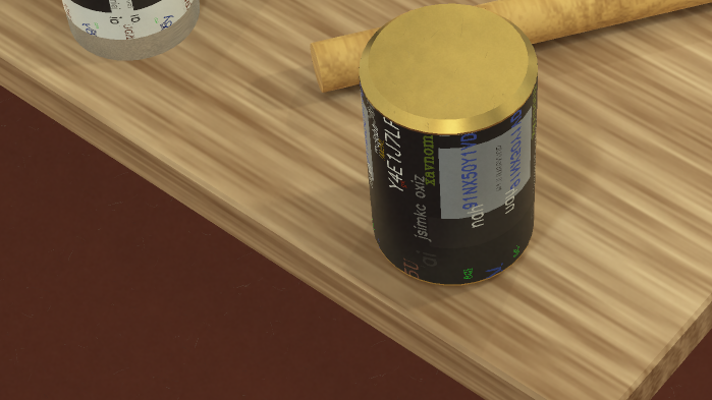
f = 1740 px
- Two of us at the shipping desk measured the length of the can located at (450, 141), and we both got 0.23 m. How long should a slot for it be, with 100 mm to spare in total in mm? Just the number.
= 330
